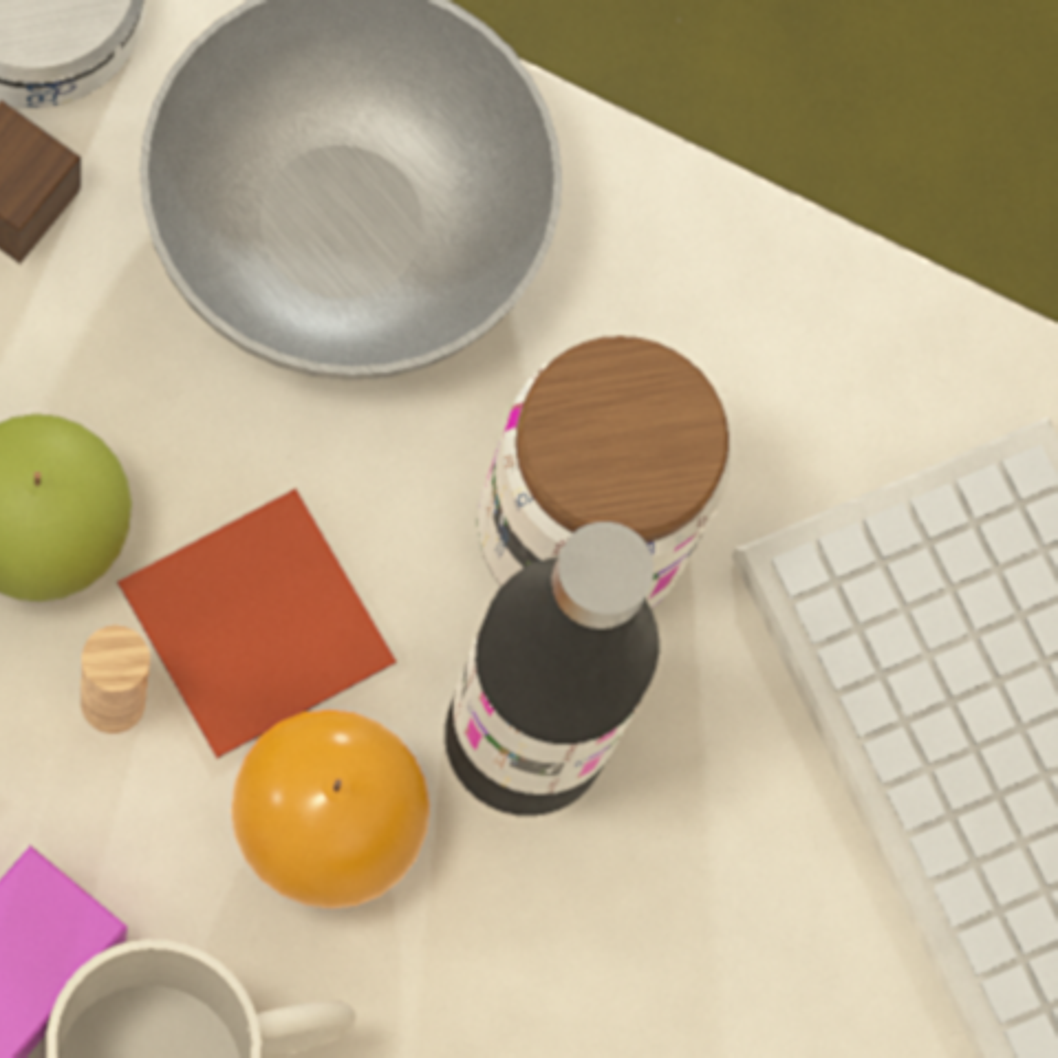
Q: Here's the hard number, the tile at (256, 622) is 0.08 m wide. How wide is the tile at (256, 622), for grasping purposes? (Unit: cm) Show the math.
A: Actual size = 8.0 cm (from the question)
There's nothing to calculate: the width is 8.0 cm.
